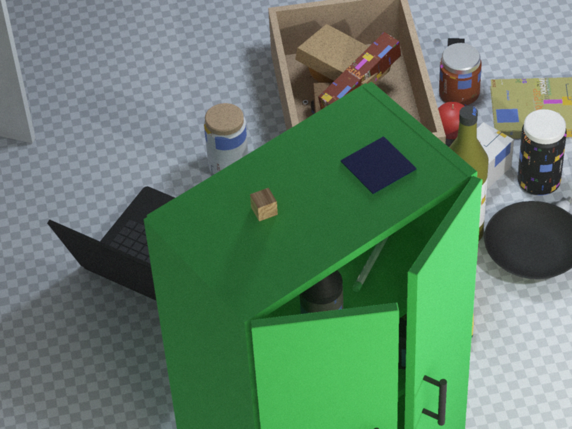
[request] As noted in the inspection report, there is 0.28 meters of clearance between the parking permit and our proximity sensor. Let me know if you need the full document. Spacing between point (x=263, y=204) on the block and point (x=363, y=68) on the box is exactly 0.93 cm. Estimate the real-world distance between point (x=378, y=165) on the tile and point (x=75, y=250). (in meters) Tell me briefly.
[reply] Somewhere around 0.78 meters.
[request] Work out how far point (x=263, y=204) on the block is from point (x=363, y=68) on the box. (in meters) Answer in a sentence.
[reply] It looks closer to 0.93 meters, so I'd double-check that 0.93 cm.
